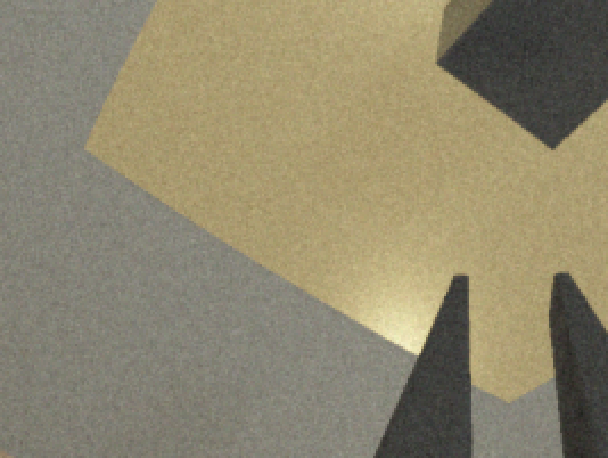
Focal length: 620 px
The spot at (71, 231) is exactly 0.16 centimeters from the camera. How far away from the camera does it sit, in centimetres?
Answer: Roughly 31 centimeters. The 0.16 centimeters figure must have the wrong number or unit.
